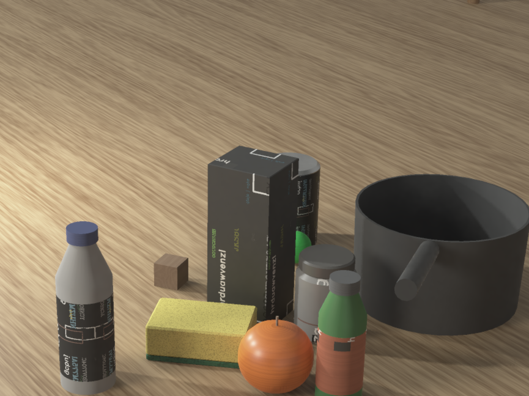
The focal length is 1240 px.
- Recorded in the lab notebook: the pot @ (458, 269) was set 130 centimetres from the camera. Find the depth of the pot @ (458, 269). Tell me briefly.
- It's 130 centimetres, as stated.
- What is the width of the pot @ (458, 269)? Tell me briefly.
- 18.5 centimetres wide.
